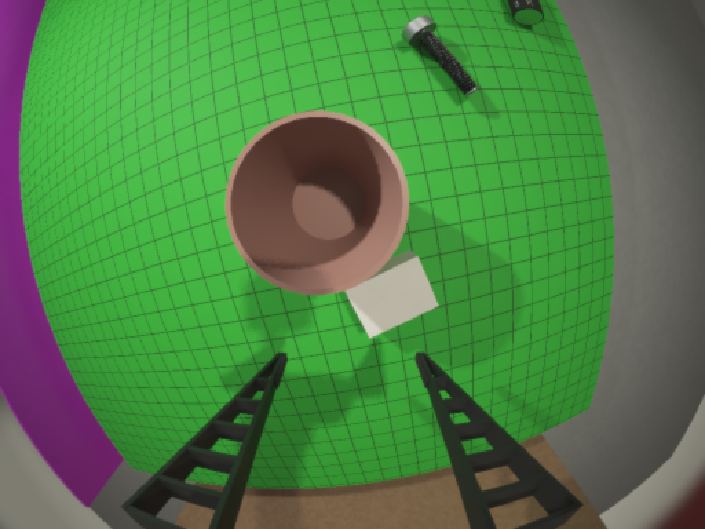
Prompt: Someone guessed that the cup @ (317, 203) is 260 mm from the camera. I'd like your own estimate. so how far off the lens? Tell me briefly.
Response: Close to 213 mm.

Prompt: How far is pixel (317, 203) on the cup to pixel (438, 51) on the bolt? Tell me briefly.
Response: Looks like 157 mm.

